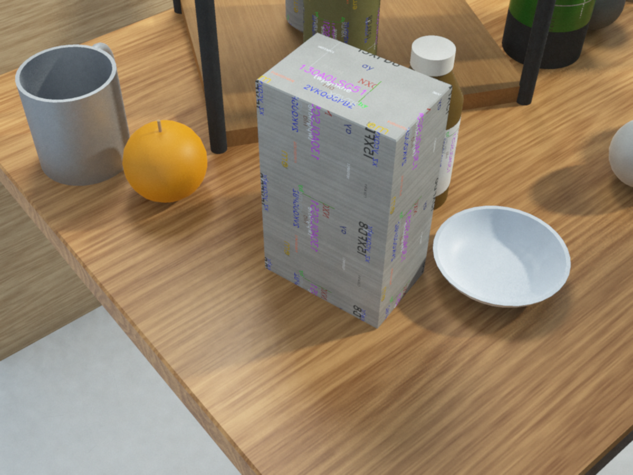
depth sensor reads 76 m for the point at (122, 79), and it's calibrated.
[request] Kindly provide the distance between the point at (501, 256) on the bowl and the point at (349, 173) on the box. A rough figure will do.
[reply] About 18 centimetres
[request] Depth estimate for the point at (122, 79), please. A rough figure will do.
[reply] 76 m can't be right. It looks like about 76 centimetres.
